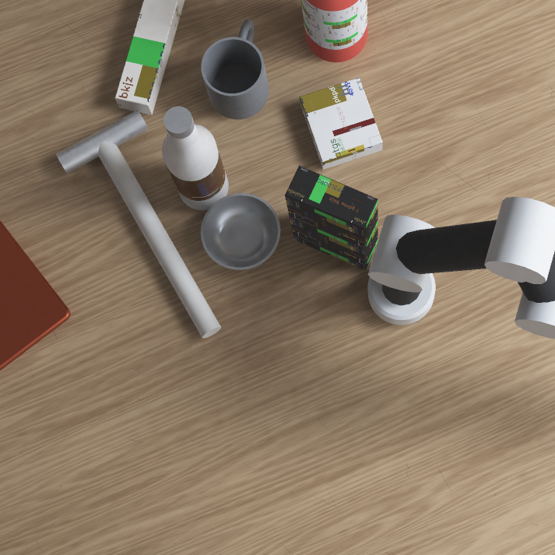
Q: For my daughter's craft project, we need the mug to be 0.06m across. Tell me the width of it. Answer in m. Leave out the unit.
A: 0.07
